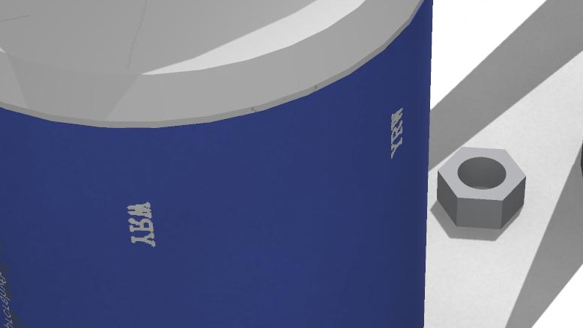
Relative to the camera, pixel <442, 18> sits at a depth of 38 cm.
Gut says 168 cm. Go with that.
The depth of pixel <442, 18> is 38 cm.
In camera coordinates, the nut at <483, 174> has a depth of 33 cm.
